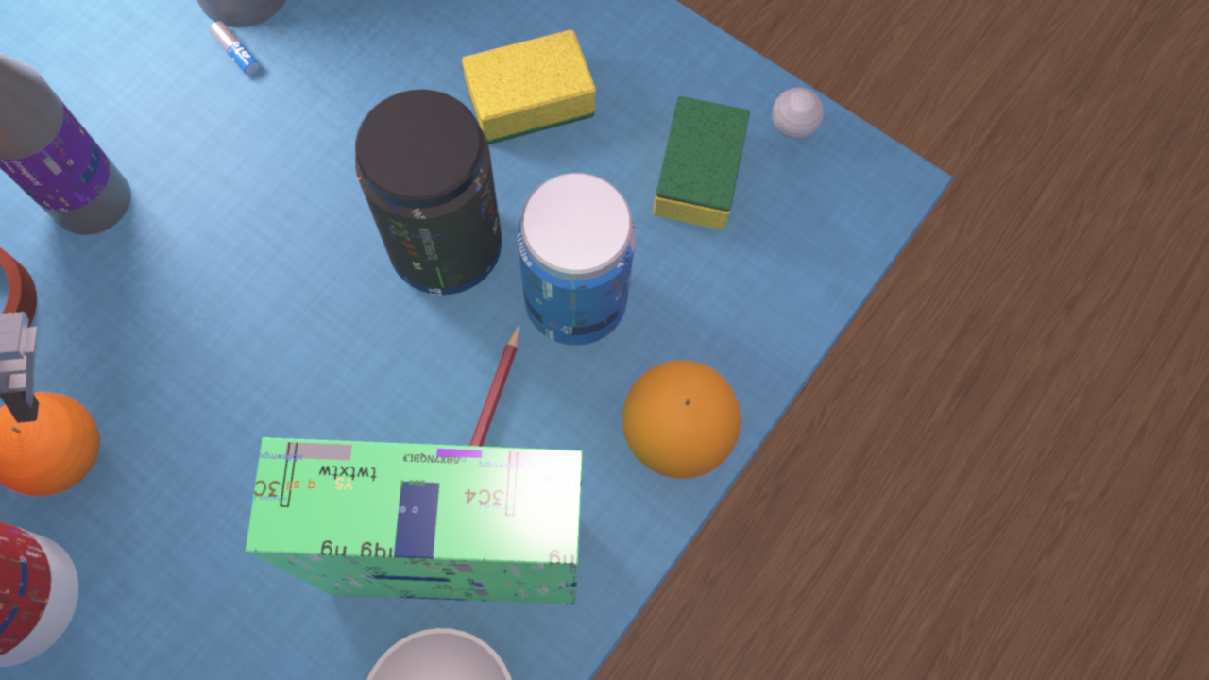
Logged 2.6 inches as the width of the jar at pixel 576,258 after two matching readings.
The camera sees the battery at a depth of 30.4 inches.
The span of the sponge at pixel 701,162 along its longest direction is 3.4 inches.
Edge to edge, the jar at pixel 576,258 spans 2.6 inches.
